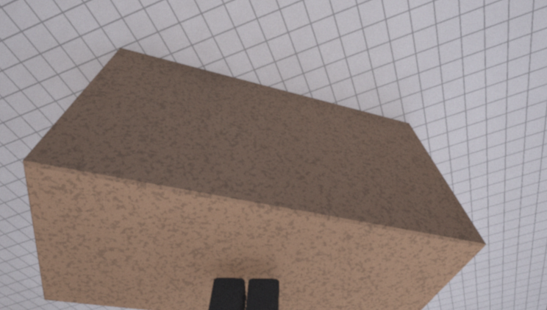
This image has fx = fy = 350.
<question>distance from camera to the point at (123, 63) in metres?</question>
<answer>0.139</answer>
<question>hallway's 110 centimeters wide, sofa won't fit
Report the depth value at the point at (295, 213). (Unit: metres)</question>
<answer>0.102</answer>
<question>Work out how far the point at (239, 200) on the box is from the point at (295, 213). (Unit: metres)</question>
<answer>0.017</answer>
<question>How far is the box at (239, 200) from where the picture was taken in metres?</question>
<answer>0.099</answer>
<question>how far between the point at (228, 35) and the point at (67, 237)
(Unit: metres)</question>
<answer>0.095</answer>
